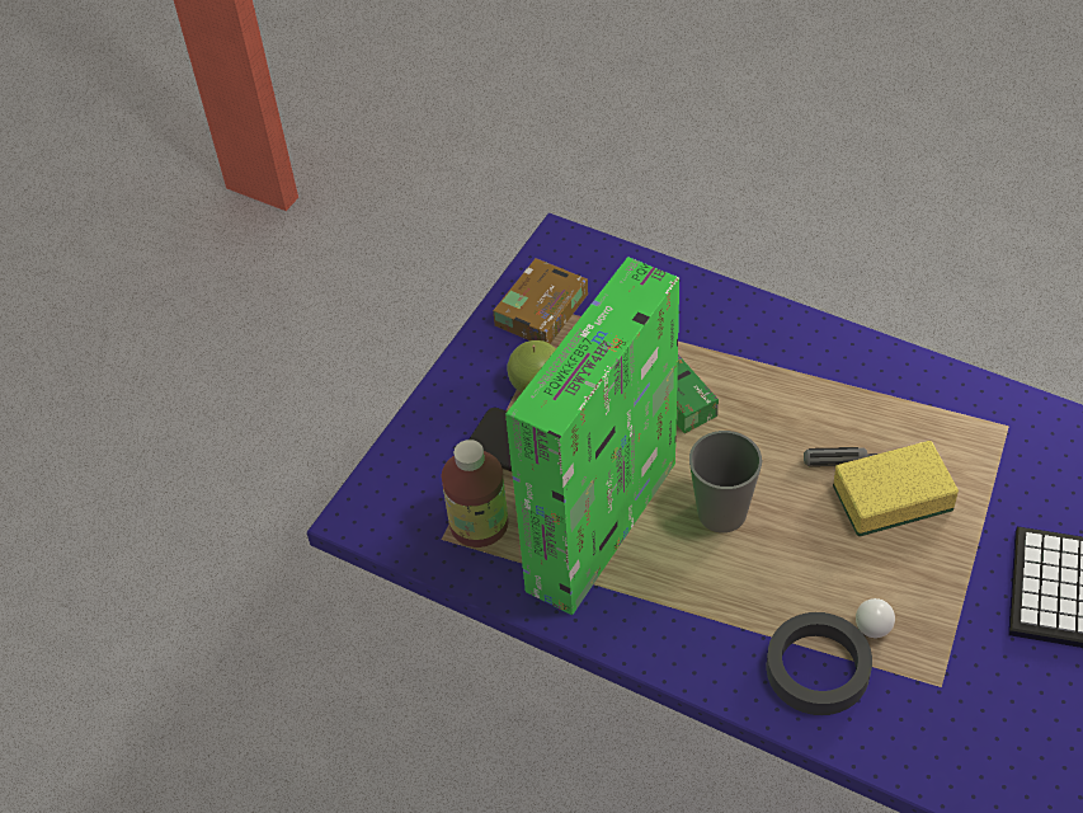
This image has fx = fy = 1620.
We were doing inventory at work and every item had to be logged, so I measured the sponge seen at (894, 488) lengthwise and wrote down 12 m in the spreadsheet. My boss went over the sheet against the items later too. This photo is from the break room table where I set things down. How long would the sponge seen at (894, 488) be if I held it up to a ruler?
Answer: Roughly 12 cm. The 12 m figure must have the wrong number or unit.
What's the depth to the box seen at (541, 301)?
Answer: 191 cm
